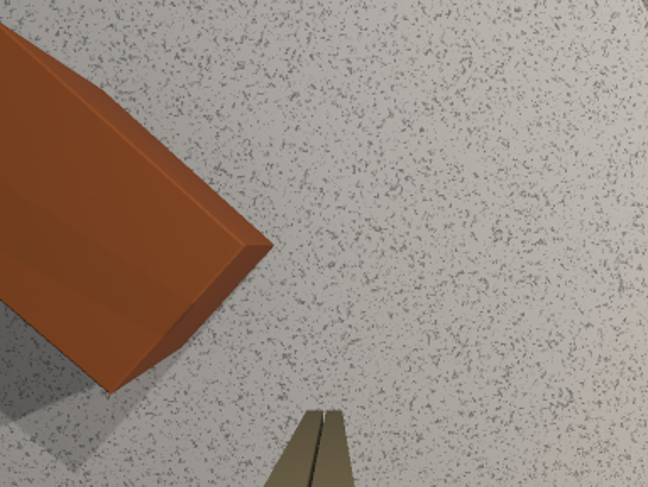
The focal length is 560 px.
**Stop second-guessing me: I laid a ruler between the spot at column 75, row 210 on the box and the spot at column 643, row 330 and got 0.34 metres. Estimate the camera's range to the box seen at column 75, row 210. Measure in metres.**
0.25 metres

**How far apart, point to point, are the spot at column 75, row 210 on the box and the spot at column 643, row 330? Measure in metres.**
0.34 metres

